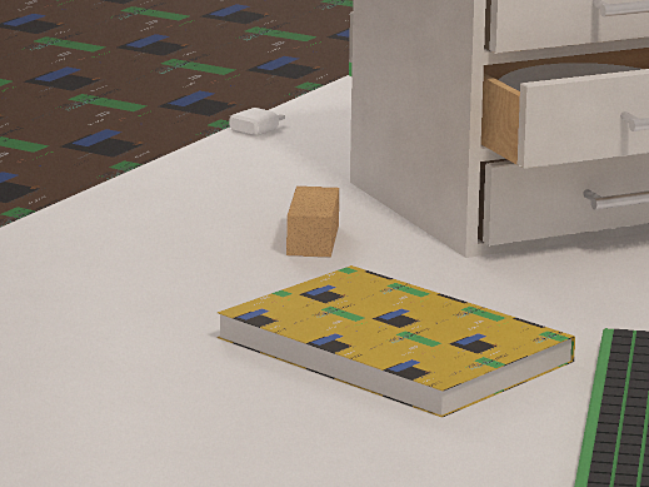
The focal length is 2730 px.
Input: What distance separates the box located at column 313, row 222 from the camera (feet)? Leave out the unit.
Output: 8.1
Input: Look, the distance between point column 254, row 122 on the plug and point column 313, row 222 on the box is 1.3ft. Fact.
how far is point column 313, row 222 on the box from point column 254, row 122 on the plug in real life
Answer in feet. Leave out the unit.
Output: 1.3
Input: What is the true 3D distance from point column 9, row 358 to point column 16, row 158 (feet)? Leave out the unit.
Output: 10.8
